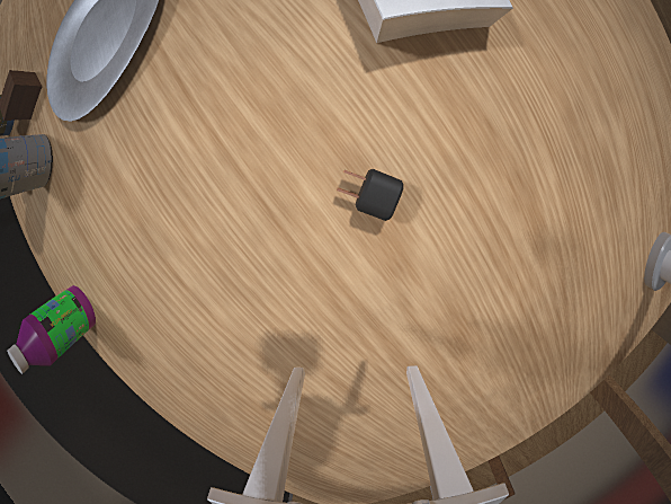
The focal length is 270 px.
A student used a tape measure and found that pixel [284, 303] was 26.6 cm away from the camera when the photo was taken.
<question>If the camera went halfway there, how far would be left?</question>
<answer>13.3 cm</answer>
